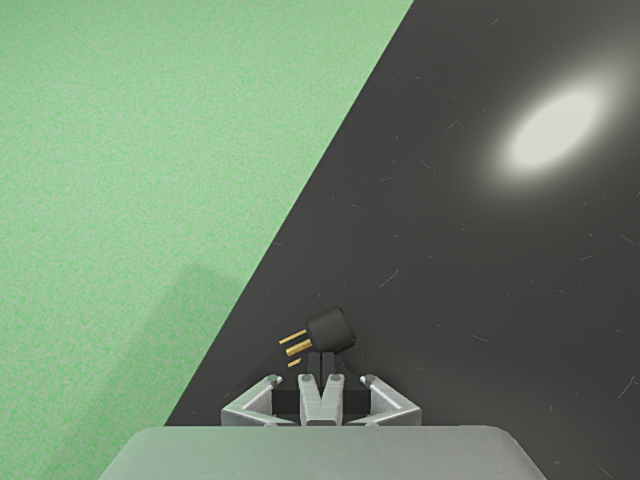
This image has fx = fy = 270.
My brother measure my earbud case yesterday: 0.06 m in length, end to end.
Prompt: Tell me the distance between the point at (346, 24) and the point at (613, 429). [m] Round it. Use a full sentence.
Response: The straight-line distance between the point at (346, 24) and the point at (613, 429) is 1.65 m.

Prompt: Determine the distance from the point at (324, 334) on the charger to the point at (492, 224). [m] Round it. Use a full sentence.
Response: In the real scene, the point at (324, 334) on the charger and the point at (492, 224) are separated by 0.15 m, point to point.

